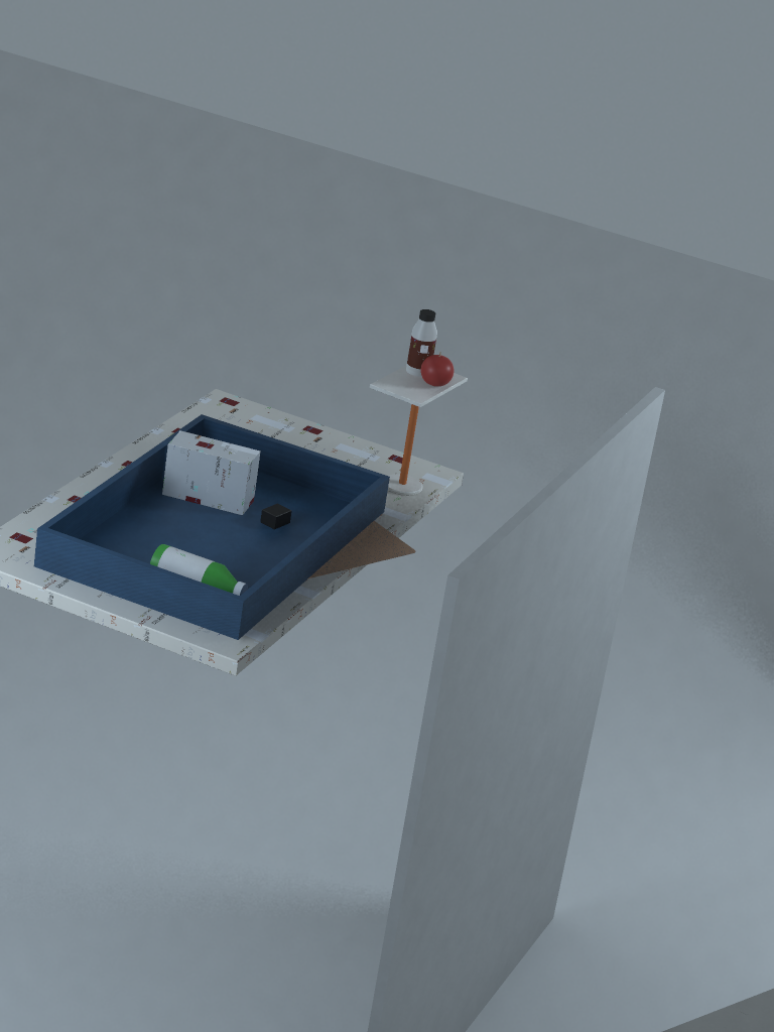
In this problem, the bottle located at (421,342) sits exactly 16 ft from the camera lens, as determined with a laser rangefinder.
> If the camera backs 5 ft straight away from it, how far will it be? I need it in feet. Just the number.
21
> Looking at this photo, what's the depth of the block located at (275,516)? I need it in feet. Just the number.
15.5
